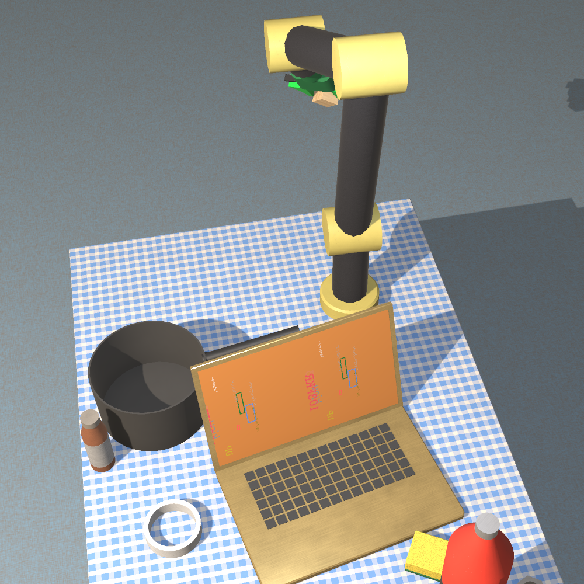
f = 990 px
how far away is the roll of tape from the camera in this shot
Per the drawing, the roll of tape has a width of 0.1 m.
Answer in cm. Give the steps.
Physical size = 10.0 cm (from the question)
Edge pixels: (145, 535), (200, 521)
Size in the image = √((200 - 145)² + (535 - 521)²) = 57 px
Distance = focal length × physical size / size in the image = 990 × 10.0 / 57 = 173.7 cm
